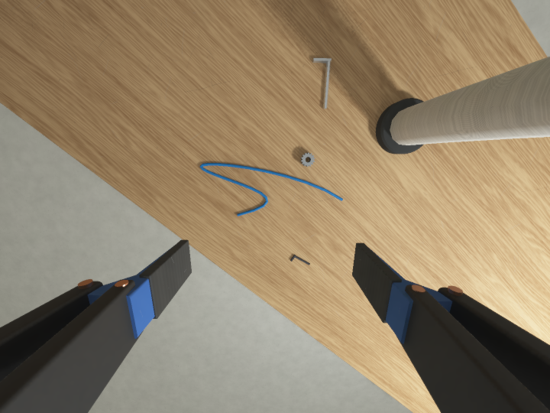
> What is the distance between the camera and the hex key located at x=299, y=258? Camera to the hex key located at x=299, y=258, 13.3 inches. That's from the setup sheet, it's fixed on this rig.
The hex key located at x=299, y=258 is at a depth of 13.3 inches.
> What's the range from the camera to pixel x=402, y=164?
The camera sees pixel x=402, y=164 at a depth of 11.8 inches.
